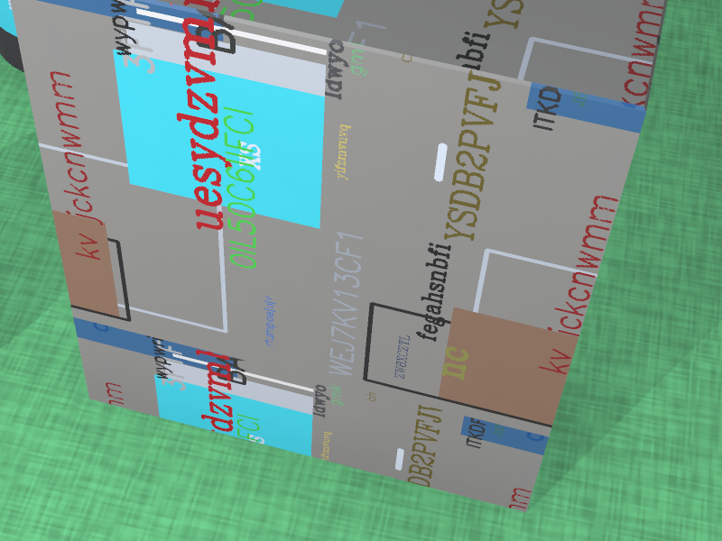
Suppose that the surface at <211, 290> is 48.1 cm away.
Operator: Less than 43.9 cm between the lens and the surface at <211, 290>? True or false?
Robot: False
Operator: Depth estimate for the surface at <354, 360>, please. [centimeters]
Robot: 49
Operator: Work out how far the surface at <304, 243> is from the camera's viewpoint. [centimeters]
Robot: 44.7
